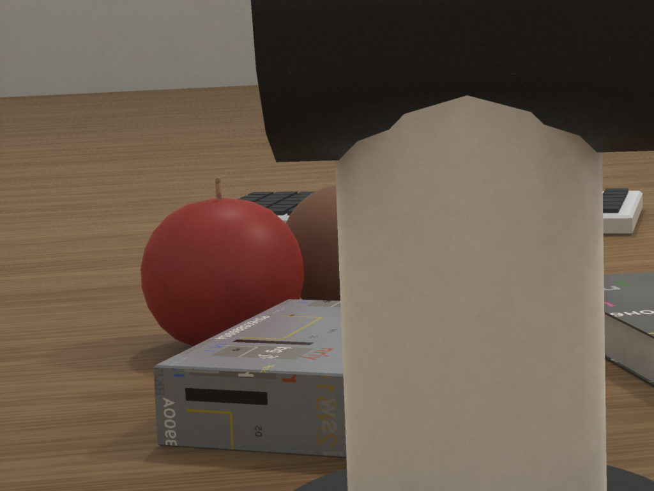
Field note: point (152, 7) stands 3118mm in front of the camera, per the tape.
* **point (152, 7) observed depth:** 3118mm
